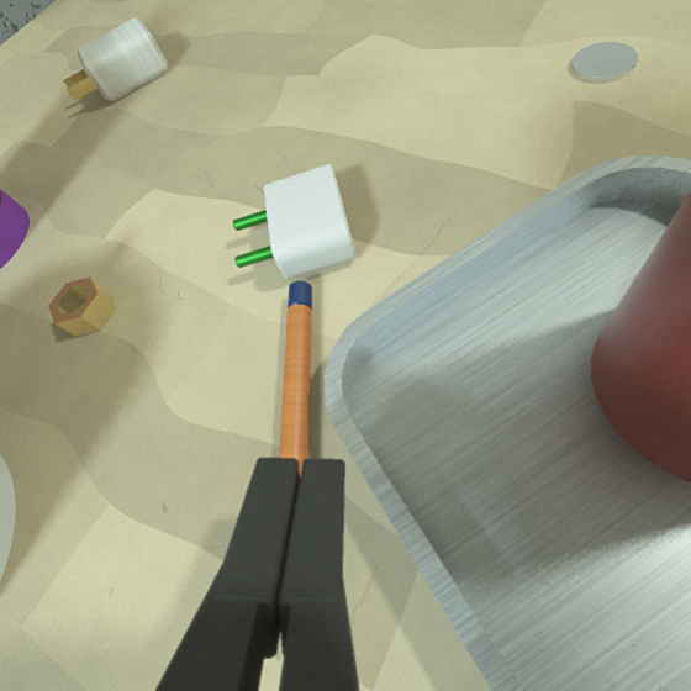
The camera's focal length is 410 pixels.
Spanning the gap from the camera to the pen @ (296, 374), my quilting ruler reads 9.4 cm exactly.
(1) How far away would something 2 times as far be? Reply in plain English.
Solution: Going by the figure you gave, it's 18.8 cm.
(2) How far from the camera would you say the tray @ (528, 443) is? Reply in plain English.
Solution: 8 cm from the camera.
